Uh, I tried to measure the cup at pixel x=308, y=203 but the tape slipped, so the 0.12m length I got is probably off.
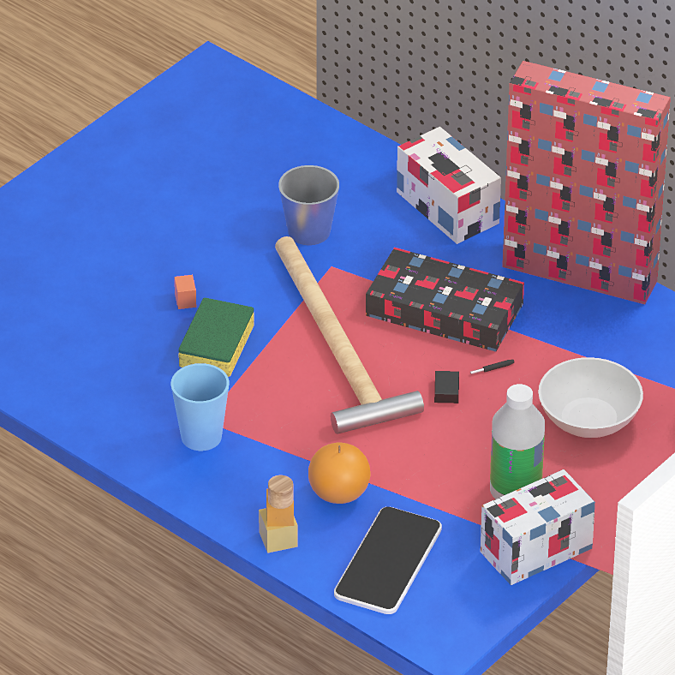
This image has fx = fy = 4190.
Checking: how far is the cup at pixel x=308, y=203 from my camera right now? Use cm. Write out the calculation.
Actual size ≈ 10.0 cm
Endpoints: (308, 165), (308, 244)
Size in the image = 244 - 165 = 79 px
Distance from the camera = focal length × actual size / size in the image = 4190 × 10.0 / 79 = 530.4 cm
